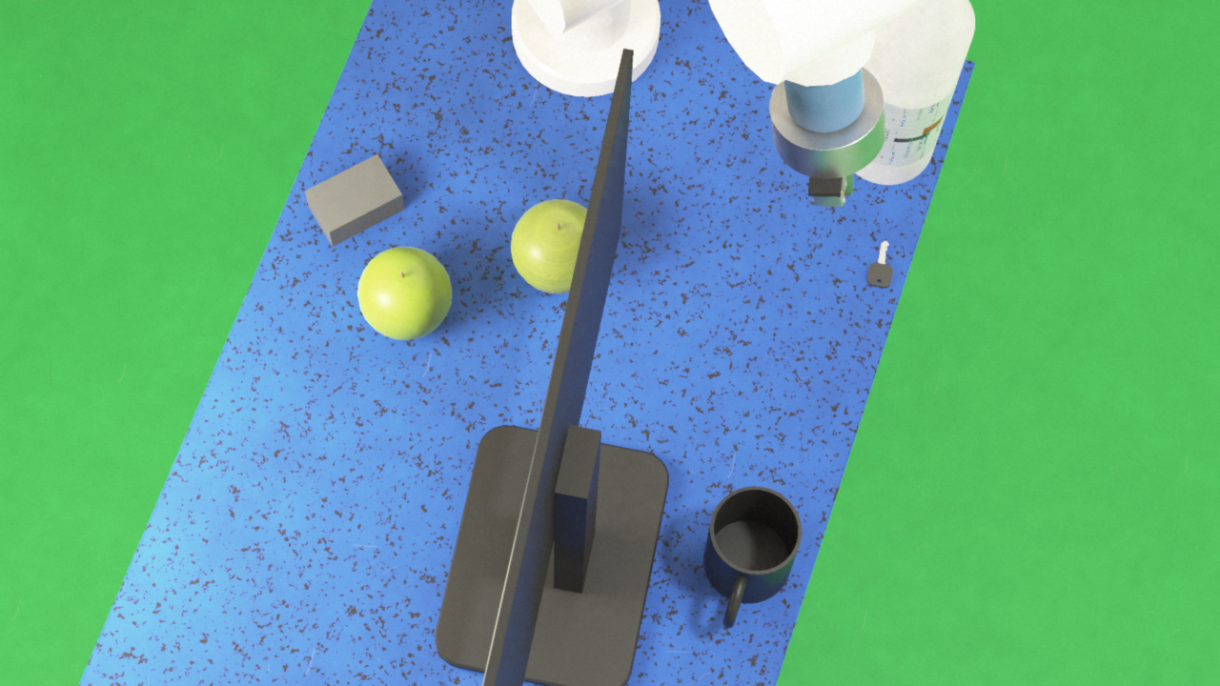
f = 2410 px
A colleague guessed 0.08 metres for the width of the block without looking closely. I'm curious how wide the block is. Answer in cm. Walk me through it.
Distance: about 216.1 cm
Edge pixels: (316, 220), (393, 180)
Apparent span = sqrt((393 - 316)^2 + (220 - 180)^2) = 87 px
Real span = distance * apparent span / focal length = 216.1 * 87 / 2410 = 7.8 cm
